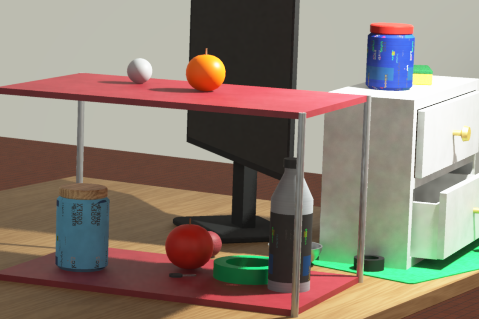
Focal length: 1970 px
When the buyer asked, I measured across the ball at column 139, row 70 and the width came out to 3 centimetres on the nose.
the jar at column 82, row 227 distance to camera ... 236 centimetres
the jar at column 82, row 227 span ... 11 centimetres
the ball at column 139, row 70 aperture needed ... 3 centimetres
